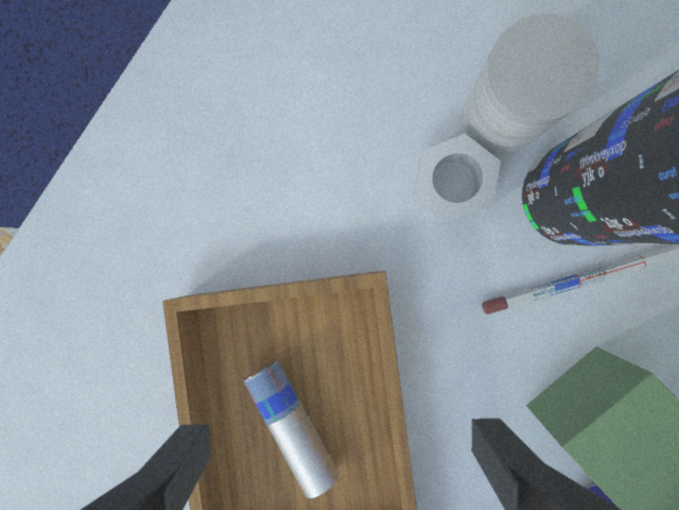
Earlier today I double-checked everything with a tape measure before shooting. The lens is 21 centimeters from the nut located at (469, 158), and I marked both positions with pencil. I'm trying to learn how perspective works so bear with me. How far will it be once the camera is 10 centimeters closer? Going by the figure you gave, it's 11 centimeters.
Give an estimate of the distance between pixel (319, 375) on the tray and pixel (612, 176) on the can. I get 16.9 centimeters.
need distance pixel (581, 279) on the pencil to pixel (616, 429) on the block Straight line: 7.2 centimeters.
